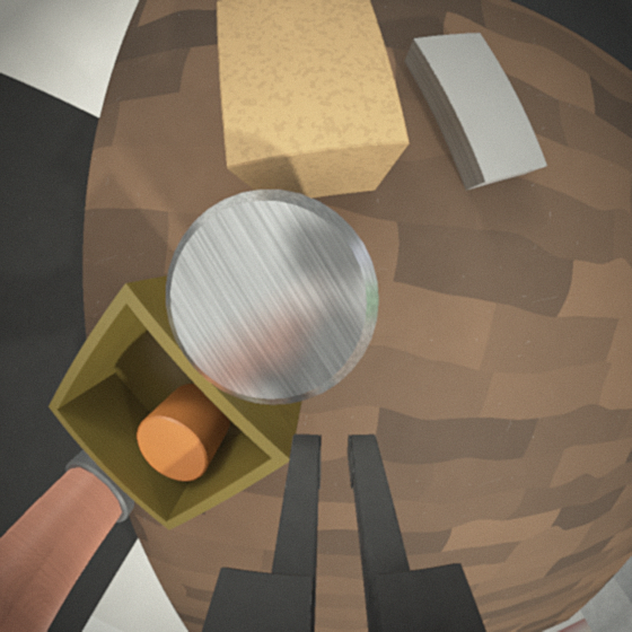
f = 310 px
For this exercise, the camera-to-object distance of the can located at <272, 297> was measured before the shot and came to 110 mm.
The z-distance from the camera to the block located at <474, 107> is 190 mm.
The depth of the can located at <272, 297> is 110 mm.
